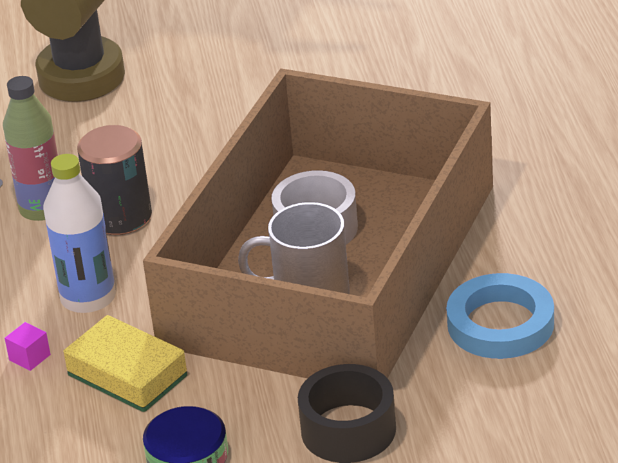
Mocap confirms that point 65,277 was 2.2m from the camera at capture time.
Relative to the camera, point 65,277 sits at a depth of 2.2m.
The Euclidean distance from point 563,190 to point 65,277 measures 0.5m.
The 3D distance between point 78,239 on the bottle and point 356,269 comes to 0.3m.
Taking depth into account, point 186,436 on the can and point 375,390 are 0.2m apart.
